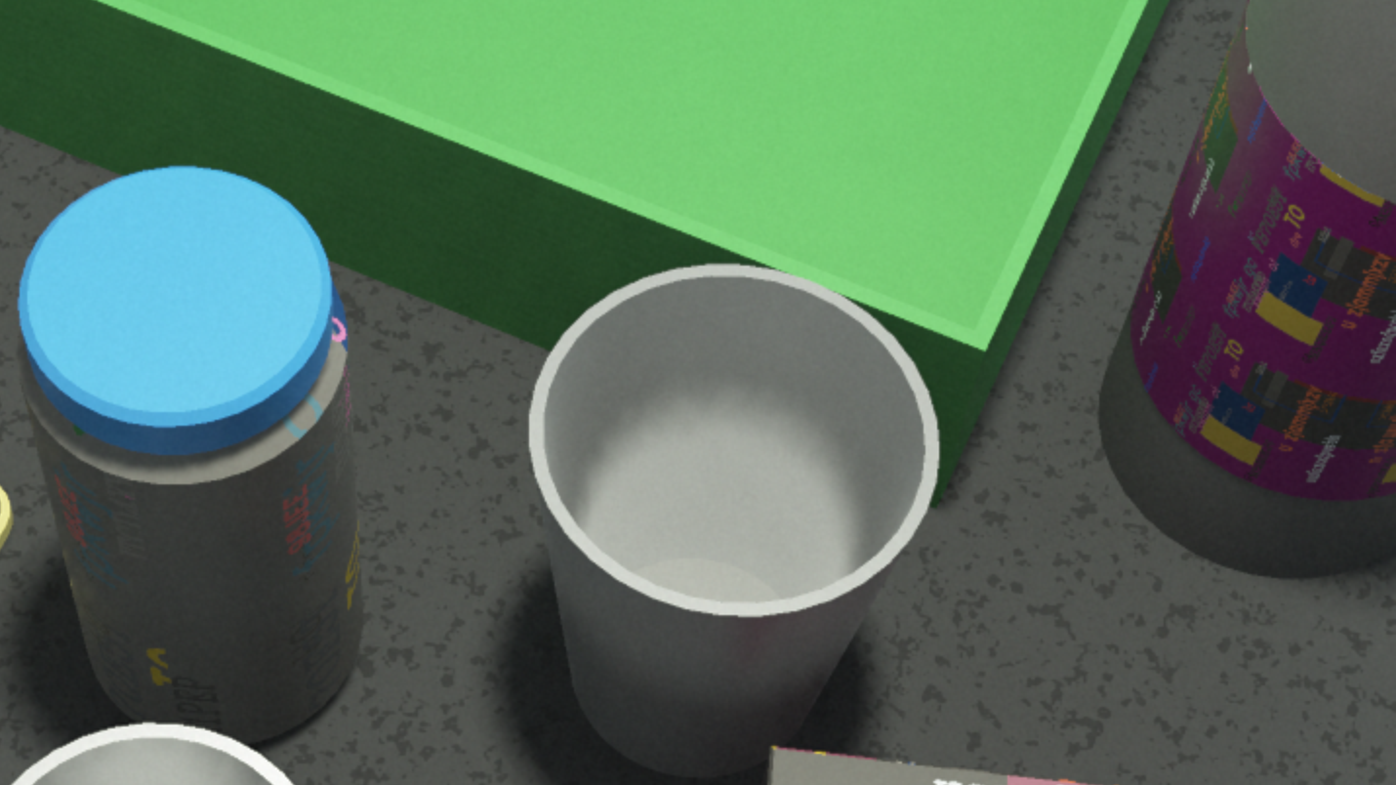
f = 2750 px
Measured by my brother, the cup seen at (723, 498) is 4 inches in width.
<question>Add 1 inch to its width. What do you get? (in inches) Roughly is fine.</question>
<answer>That would be 5 inches.</answer>
